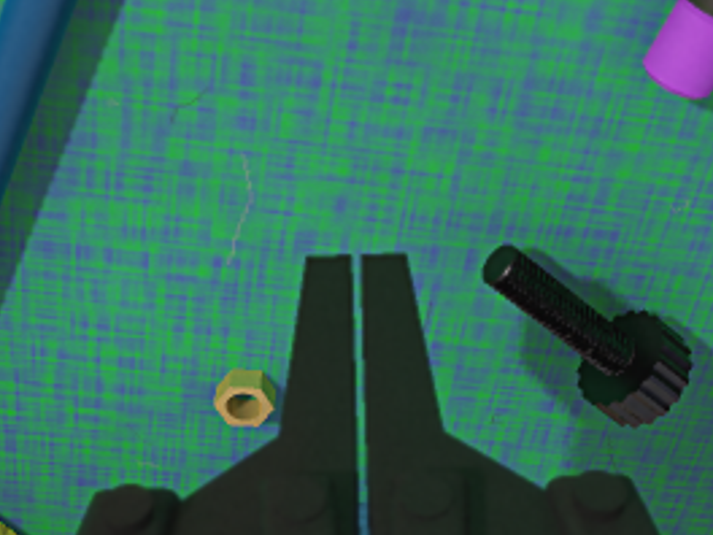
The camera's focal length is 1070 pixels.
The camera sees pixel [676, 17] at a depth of 15 centimetres.
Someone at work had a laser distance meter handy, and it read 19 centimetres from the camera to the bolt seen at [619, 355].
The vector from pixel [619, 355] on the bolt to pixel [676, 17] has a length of 6 centimetres.
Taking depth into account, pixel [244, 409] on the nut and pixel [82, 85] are 7 centimetres apart.
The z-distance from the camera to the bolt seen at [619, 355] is 19 centimetres.
